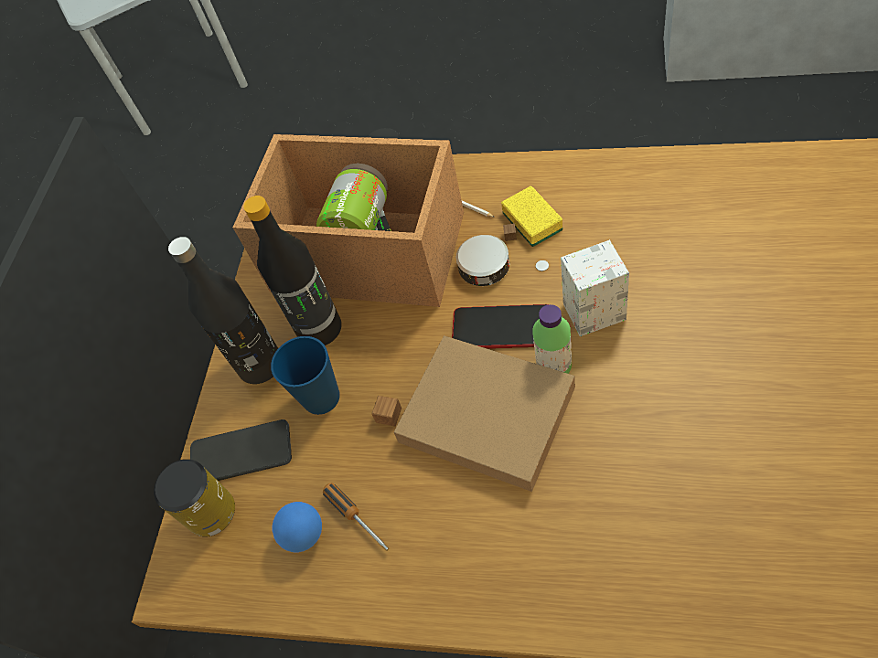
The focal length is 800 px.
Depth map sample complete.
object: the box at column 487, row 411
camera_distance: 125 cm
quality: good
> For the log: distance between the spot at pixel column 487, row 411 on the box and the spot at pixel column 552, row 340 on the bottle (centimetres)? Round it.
15
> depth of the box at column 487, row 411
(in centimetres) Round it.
125
